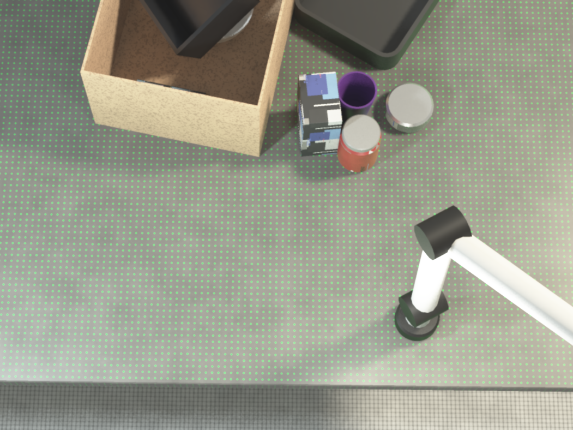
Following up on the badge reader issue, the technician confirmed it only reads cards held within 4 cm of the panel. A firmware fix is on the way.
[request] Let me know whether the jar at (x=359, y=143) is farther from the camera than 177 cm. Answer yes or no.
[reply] Yes.
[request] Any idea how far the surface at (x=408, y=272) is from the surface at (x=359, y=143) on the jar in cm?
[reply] 24 cm.
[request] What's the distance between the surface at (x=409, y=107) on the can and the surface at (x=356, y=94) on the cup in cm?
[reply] 10 cm.
